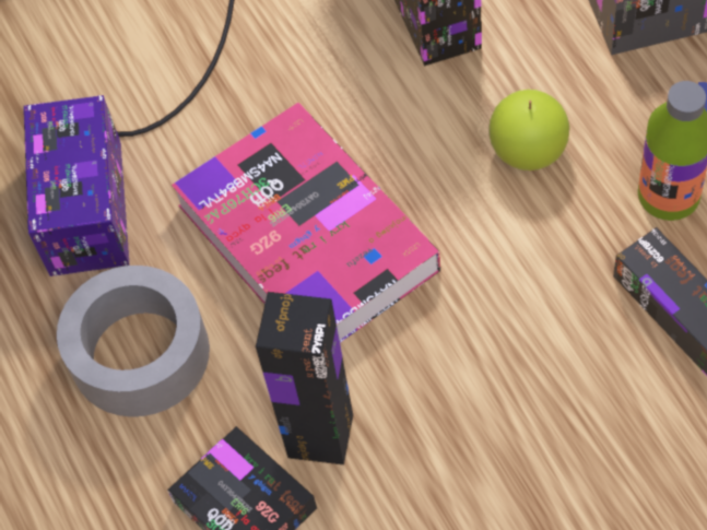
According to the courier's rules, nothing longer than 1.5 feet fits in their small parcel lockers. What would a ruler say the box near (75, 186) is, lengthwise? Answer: approximately 0.5 feet
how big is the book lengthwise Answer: approximately 0.7 feet
